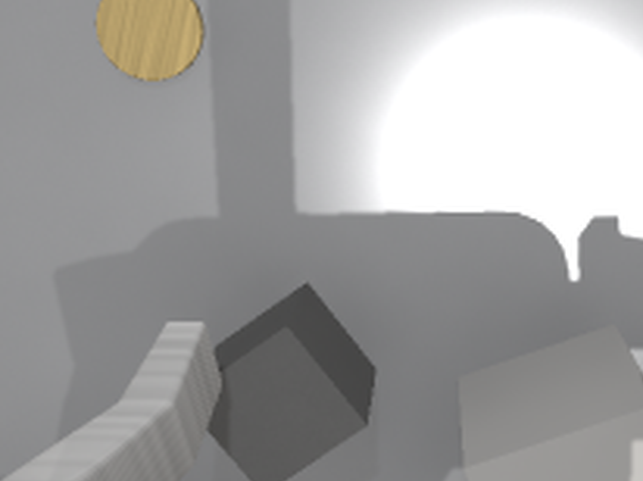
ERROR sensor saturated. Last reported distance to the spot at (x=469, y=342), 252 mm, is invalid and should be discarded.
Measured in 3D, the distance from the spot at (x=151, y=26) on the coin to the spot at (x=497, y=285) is 89 mm.
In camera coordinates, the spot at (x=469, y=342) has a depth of 177 mm.
